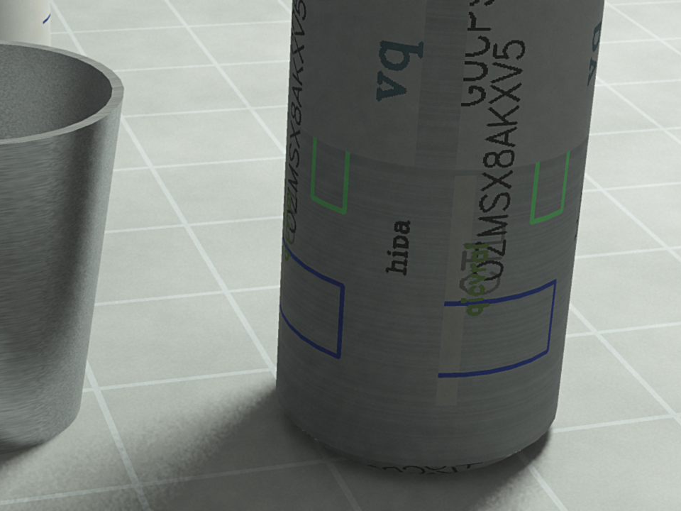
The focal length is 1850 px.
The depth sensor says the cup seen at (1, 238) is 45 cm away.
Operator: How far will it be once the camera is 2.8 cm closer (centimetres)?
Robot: 42.2 cm
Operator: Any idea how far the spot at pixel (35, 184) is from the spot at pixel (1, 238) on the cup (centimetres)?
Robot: Approximately 1.6 cm
